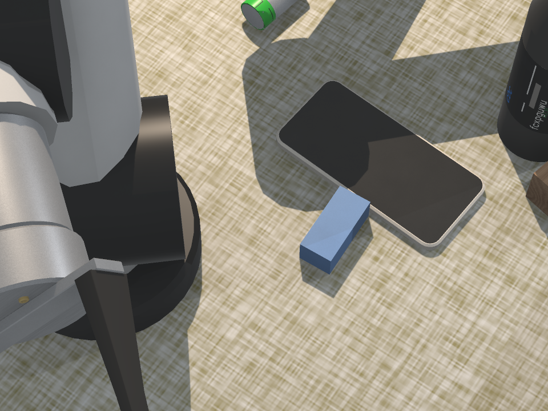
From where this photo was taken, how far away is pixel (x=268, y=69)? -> roughly 104.7 cm
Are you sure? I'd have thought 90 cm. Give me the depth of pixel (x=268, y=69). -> roughly 104.7 cm
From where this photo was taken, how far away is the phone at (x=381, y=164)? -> roughly 99.9 cm
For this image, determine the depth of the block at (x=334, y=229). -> roughly 95.8 cm
